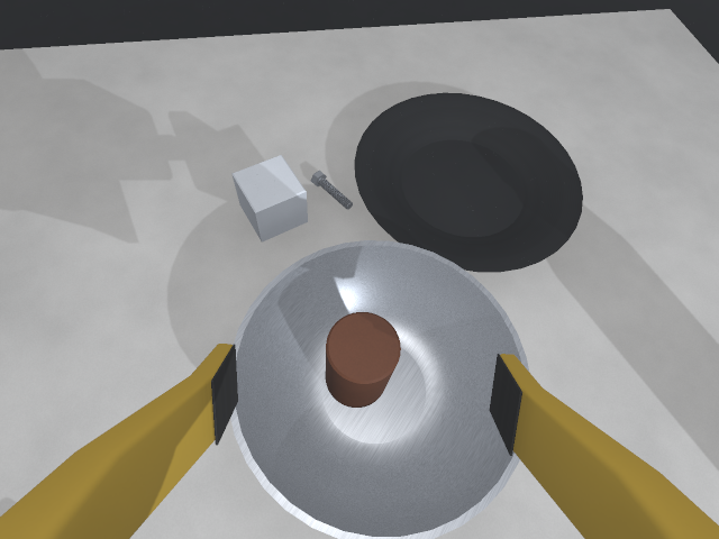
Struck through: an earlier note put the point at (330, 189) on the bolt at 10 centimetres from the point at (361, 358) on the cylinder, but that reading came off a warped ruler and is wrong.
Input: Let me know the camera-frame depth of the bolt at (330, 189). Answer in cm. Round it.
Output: Roughly 29 centimetres.
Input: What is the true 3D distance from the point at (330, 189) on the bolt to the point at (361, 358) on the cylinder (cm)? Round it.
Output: Roughly 14 centimetres.
